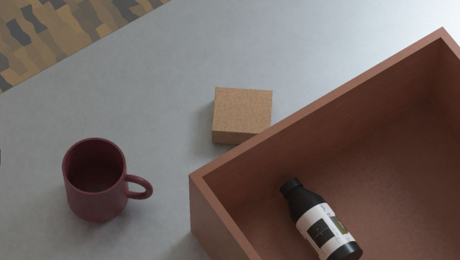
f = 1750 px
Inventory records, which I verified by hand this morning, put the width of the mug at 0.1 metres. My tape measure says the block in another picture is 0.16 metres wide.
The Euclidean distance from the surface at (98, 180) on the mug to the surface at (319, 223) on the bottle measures 0.3 metres.
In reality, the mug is 0.1 metres wide.
